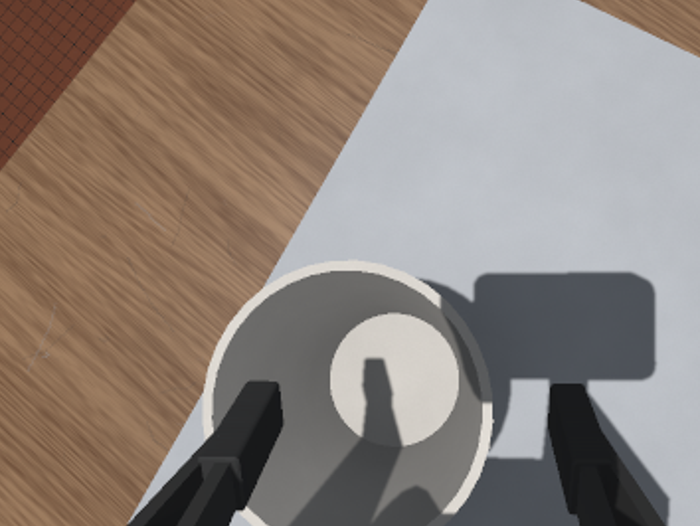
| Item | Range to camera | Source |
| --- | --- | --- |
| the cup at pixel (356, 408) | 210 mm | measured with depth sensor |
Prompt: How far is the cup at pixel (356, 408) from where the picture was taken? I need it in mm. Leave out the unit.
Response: 210

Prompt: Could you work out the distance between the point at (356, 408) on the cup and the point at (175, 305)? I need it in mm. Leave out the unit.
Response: 80

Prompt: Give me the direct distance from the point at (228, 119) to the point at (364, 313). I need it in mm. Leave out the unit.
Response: 95

